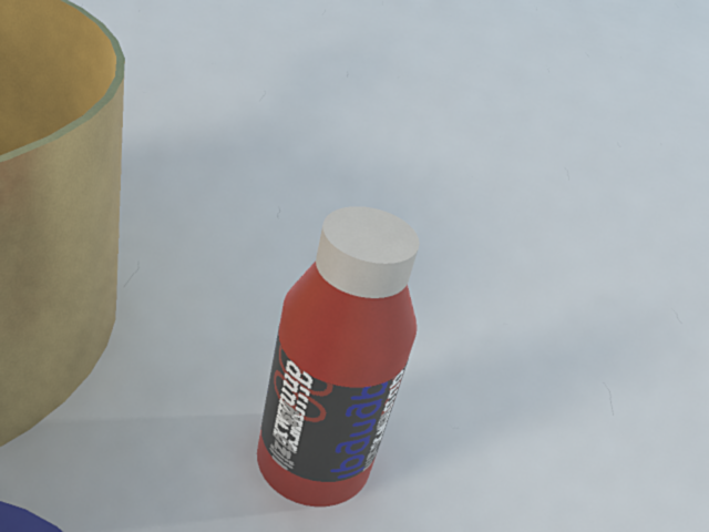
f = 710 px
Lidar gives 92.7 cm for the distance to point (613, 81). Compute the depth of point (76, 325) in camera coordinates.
33 cm
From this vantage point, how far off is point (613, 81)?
92.7 cm
